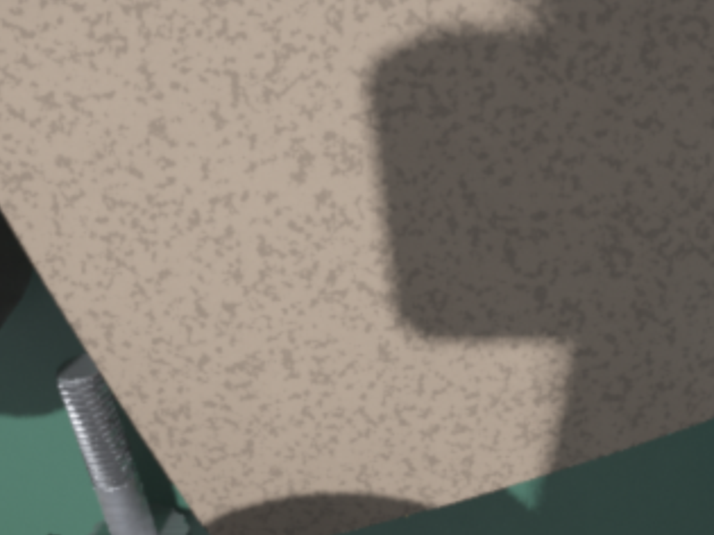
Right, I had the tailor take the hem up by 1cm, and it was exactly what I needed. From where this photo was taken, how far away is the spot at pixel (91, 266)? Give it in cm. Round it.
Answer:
12cm.
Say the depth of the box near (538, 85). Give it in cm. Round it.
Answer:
10cm.
